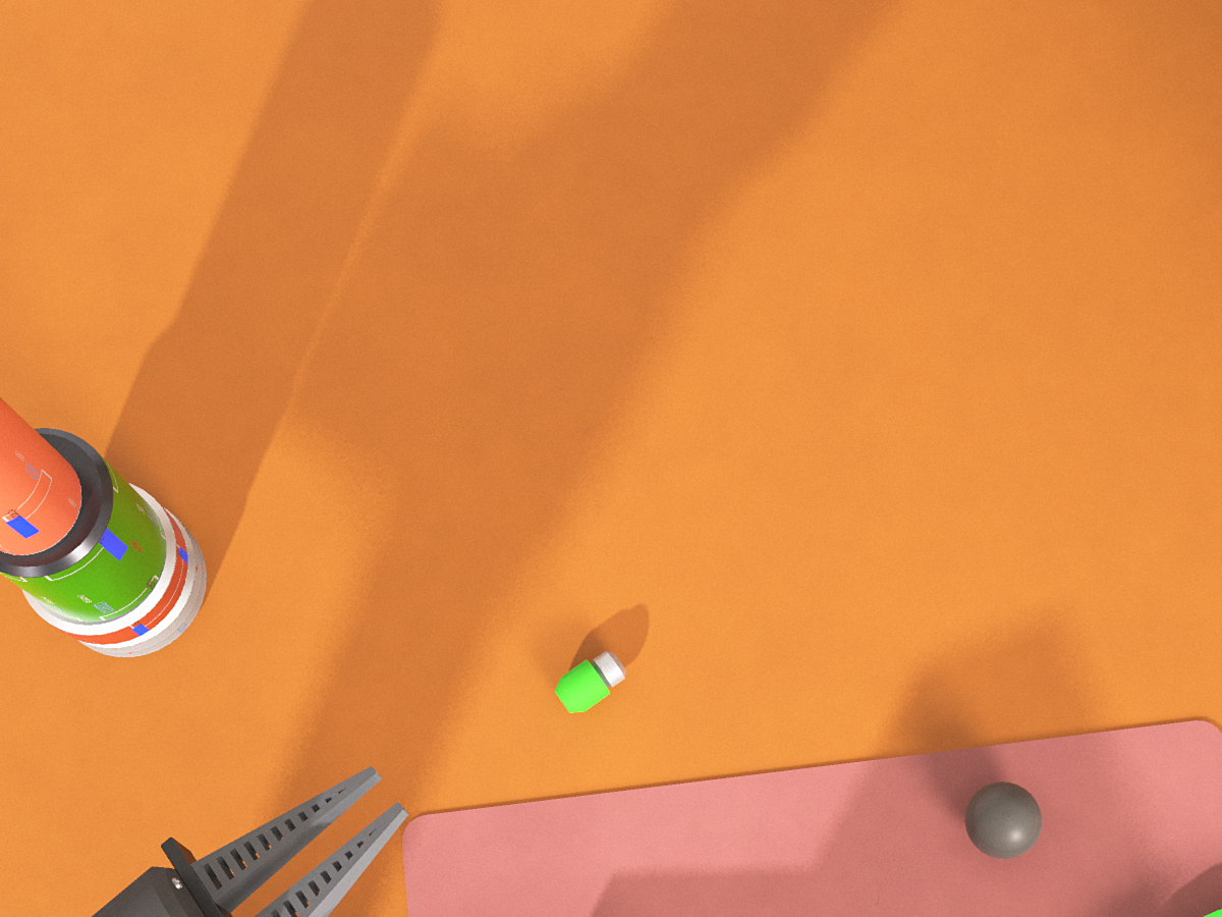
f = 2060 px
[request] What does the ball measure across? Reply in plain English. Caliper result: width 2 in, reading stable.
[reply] 2 in, as you mentioned.
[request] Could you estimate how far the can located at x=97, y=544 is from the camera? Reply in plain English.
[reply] It's 50.5 in away.
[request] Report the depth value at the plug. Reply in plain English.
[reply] The camera is 57 in from the plug.
